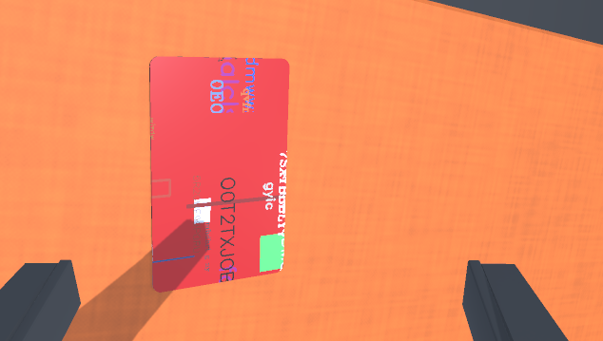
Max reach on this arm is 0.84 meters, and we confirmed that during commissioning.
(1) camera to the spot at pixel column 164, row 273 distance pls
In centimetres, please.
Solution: 23.5 cm
